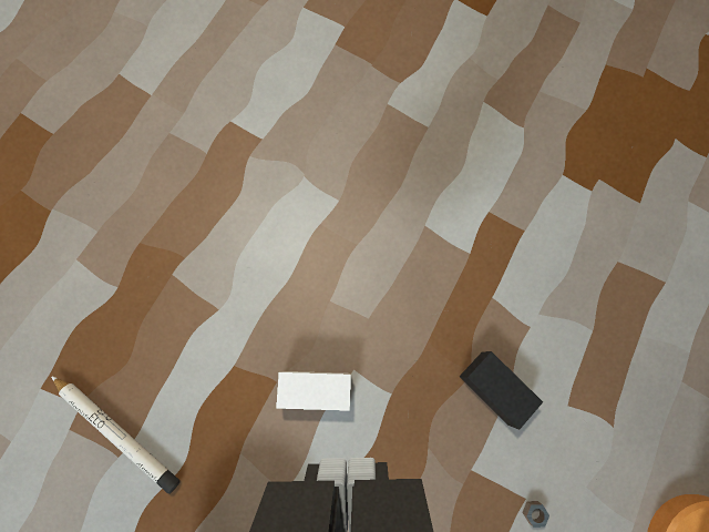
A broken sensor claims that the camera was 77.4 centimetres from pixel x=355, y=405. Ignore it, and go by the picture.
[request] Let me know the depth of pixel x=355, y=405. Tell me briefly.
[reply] Pixel x=355, y=405 is at a depth of 34.3 centimetres.
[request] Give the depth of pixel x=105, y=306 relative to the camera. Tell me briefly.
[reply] The distance between the lens and pixel x=105, y=306 is 35.6 centimetres.
